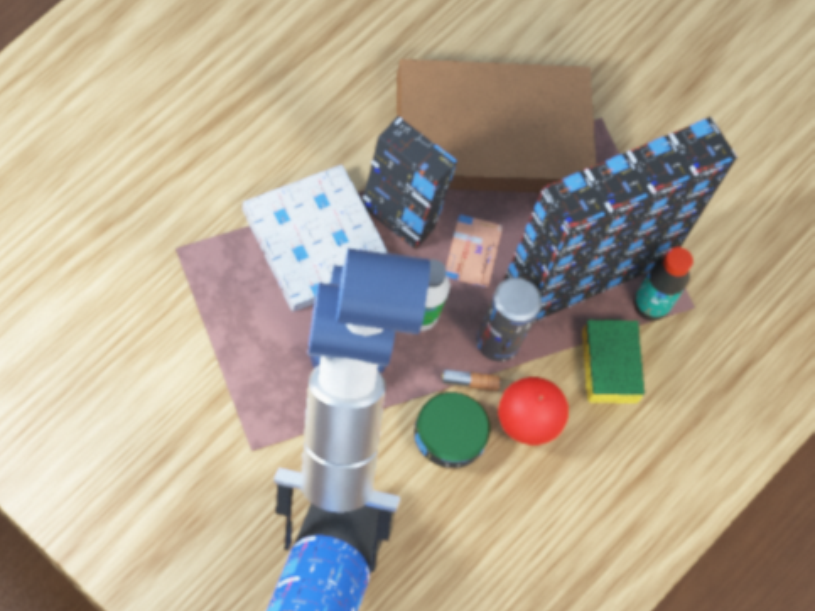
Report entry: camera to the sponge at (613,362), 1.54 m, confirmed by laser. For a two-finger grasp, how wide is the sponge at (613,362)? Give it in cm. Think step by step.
Depth ≈ 154.0 cm (from the question)
Endpoints: (584, 363), (641, 358)
Apparent size = sqrt((641 - 584)^2 + (363 - 358)^2) = 57 px
Focal length ≈ 1820 px
Actual size = depth * apparent size / focal length = 154.0 * 57 / 1820 = 4.8 cm
